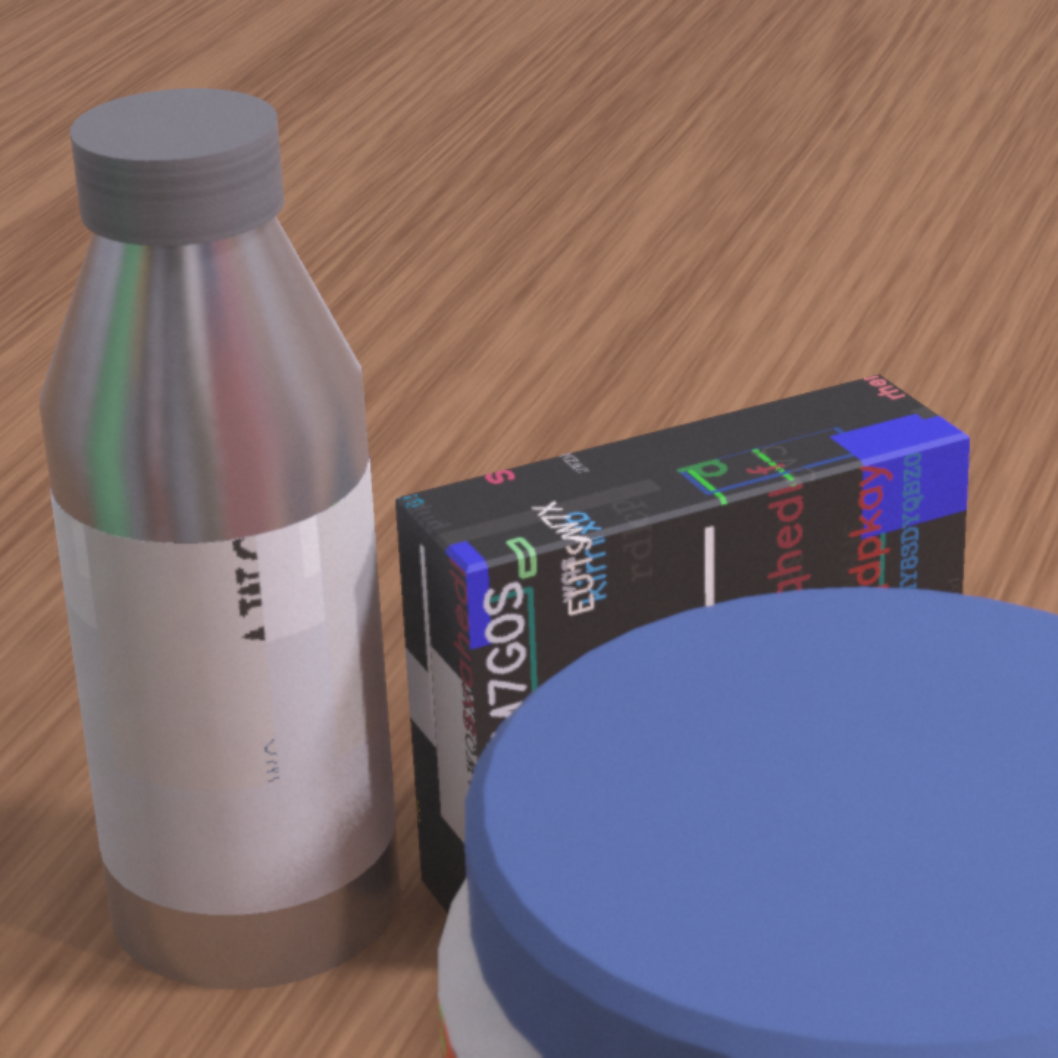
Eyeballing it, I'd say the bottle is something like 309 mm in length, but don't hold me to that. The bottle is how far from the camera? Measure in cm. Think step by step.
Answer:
Actual size ~ 14.4 cm
Opposite edges: (176, 88), (249, 988)
Size in pixels = sqrt((249 - 176)**2 + (988 - 88)**2) = 903 px
Focal length ~ 2700 px
Depth = focal length * actual size / size in pixels = 2700 * 14.4 / 903 = 43.1 cm
